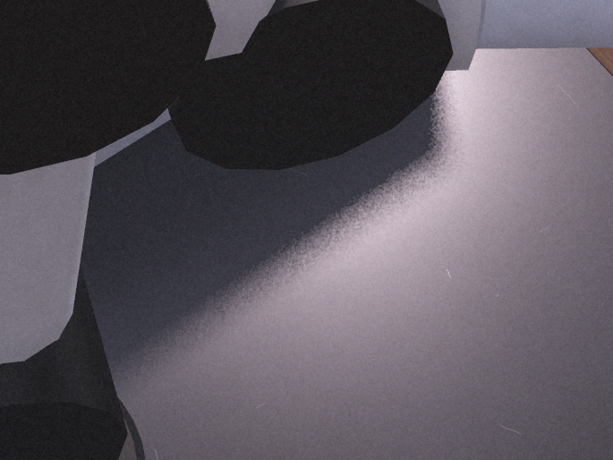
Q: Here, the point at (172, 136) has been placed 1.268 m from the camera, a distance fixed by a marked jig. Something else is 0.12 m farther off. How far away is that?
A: It works out to 1.388 m.
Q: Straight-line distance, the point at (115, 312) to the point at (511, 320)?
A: I get 0.245 m.
